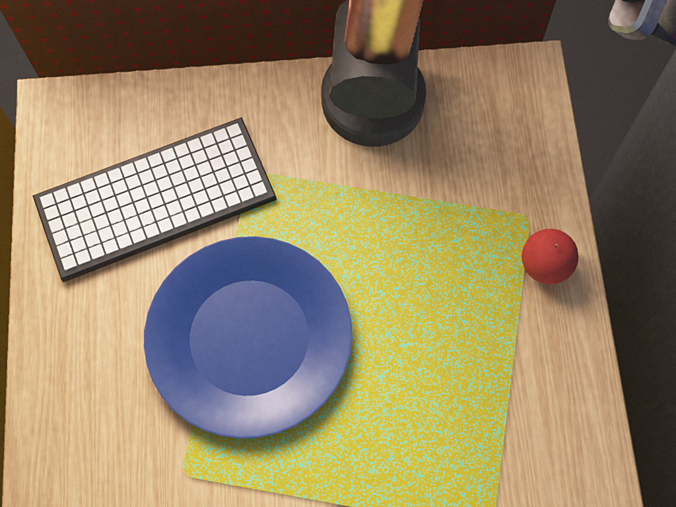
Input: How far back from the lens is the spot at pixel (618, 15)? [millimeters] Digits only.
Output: 1085
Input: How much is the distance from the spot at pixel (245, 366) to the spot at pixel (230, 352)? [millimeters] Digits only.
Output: 27
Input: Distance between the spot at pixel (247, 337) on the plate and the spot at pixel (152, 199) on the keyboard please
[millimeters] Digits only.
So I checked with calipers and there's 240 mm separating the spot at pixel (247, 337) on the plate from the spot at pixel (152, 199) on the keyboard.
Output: 240
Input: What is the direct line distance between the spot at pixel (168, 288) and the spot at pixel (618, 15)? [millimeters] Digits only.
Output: 670
